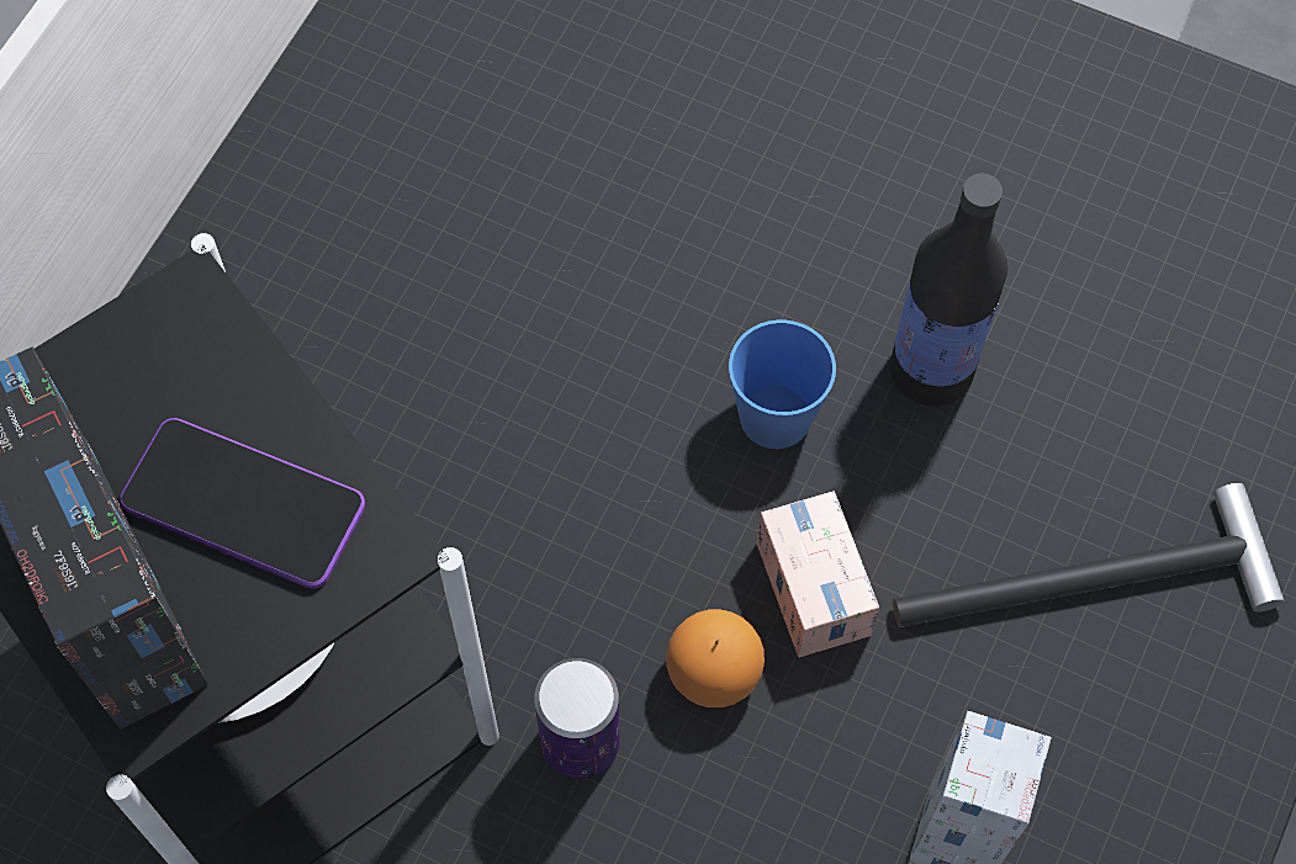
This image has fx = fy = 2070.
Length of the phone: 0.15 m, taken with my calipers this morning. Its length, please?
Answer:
0.15 m
